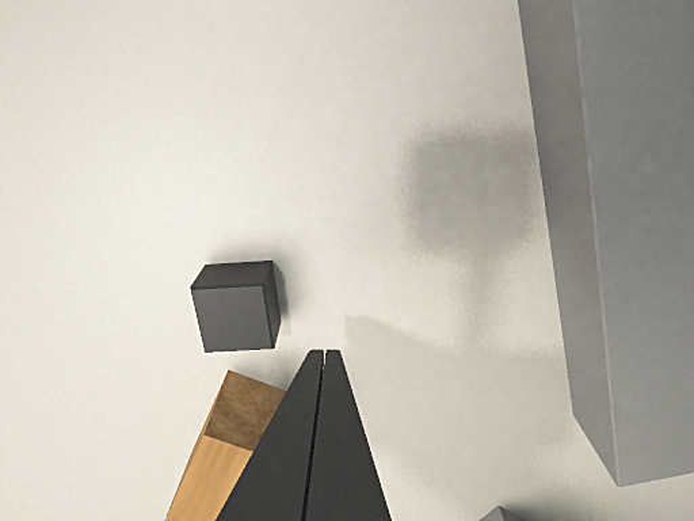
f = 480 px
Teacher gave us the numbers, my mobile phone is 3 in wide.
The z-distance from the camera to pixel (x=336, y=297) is 8.2 in.
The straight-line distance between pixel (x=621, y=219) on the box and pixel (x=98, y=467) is 10.5 in.
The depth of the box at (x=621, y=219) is 5.8 in.
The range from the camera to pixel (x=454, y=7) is 6.4 in.
